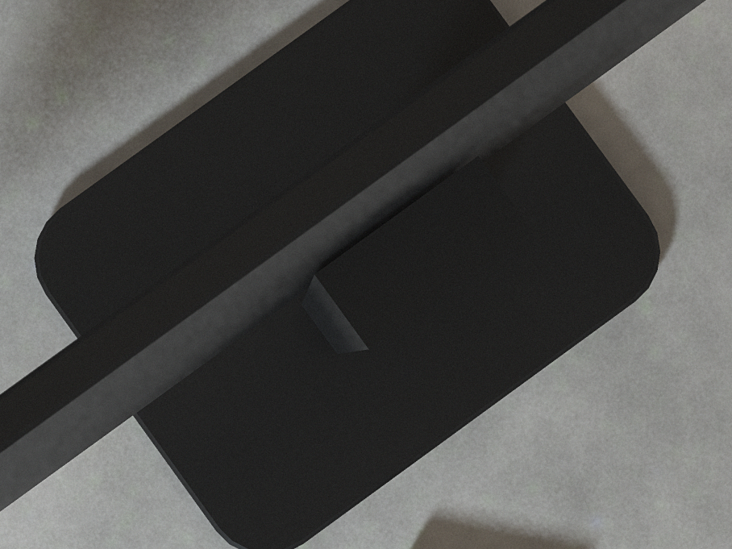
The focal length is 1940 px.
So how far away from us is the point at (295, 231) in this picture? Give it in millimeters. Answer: 325 millimetres.
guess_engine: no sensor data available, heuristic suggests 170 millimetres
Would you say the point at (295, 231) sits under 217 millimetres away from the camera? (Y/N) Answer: N.
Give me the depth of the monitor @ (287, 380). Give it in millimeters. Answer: 793 millimetres.
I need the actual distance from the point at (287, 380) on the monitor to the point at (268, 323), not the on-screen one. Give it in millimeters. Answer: 24 millimetres.
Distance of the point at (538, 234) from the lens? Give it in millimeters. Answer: 800 millimetres.
